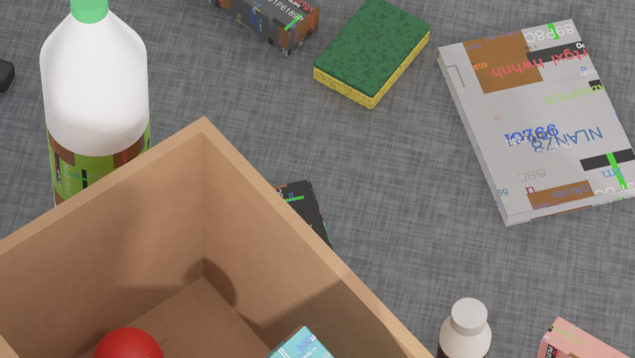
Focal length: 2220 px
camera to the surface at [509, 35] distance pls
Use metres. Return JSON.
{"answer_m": 2.14}
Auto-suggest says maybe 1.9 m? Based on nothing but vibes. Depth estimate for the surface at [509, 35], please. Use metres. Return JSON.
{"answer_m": 2.14}
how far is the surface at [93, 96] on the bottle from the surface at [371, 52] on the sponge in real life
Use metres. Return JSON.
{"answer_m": 0.39}
